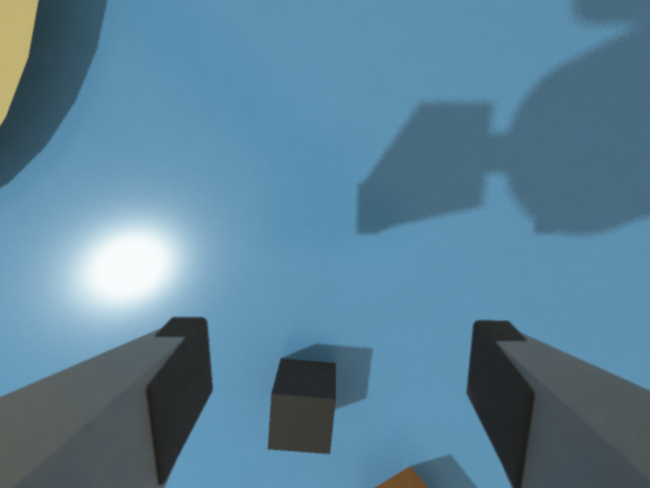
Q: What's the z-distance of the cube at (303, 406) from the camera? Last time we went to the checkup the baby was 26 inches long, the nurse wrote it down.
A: Estimated at 5.8 inches.
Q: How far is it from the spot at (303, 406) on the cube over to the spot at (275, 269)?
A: They're about 2.2 inches apart.
